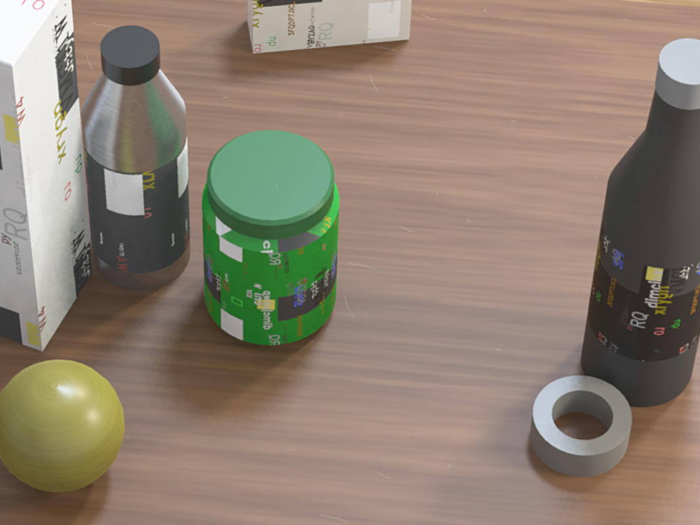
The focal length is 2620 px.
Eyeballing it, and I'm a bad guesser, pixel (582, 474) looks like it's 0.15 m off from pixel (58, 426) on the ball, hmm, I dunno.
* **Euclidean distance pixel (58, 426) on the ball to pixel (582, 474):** 0.27 m
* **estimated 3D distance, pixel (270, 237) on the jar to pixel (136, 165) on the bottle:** 0.08 m
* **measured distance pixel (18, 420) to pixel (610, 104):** 0.42 m
